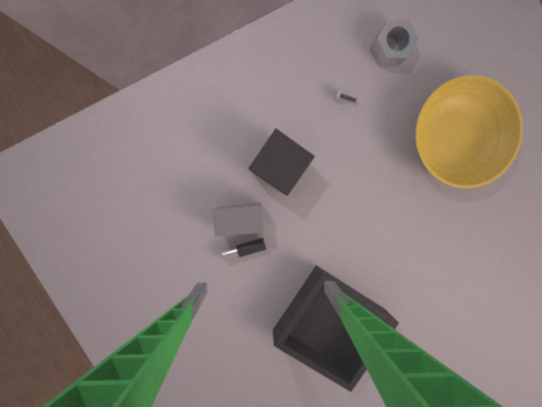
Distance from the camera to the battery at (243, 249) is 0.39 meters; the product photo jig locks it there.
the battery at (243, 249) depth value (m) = 0.39
